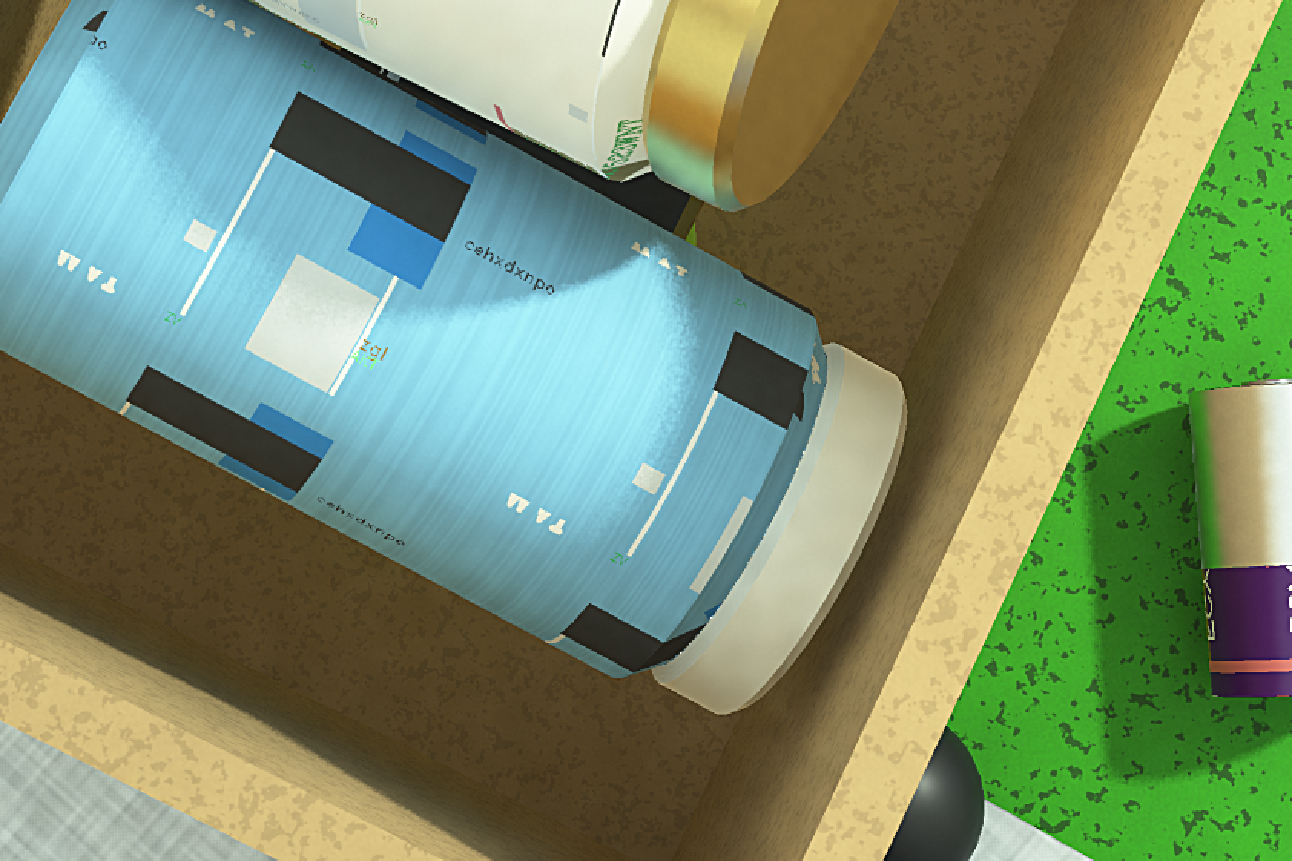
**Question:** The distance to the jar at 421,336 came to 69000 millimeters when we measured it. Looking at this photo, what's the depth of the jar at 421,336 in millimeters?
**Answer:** Roughly 516 millimeters. The 69000 millimeters figure must have the wrong number or unit.

